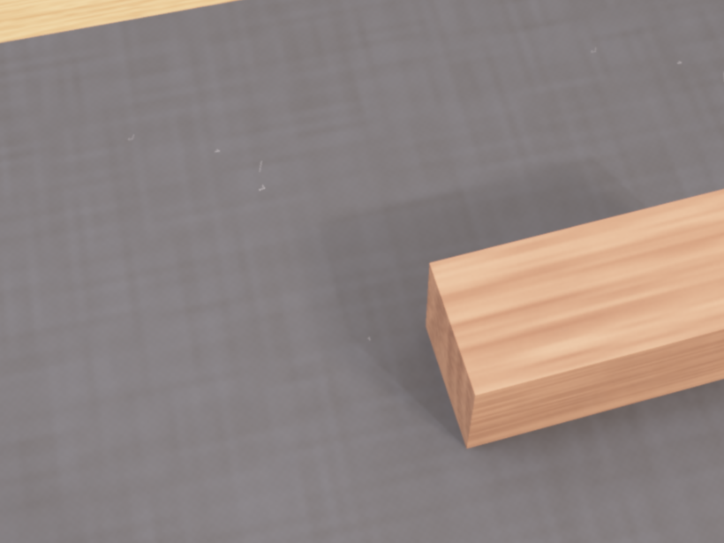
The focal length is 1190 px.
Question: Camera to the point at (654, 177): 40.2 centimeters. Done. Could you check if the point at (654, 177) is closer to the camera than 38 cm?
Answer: Nope.

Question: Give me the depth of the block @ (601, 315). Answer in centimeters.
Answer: ~33.2 cm.

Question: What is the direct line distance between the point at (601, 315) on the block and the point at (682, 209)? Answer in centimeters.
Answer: ~4.4 cm.

